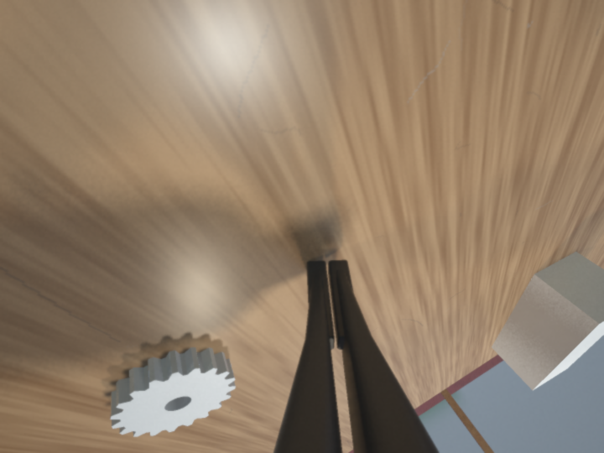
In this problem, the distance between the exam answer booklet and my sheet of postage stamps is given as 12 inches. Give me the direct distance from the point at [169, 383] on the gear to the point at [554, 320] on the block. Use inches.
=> About 11.4 inches.
